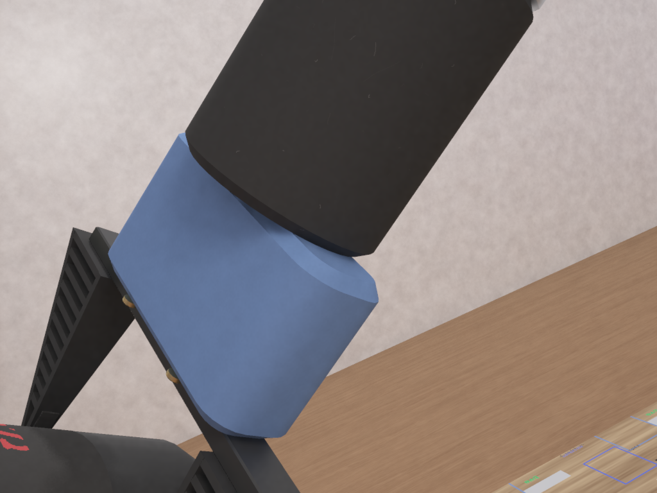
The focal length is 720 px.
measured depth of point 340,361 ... 139.7 inches.
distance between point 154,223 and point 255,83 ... 2.4 inches.
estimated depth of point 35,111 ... 115.2 inches.
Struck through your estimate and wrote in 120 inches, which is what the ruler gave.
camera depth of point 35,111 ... 120 inches.
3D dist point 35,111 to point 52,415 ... 121.4 inches.
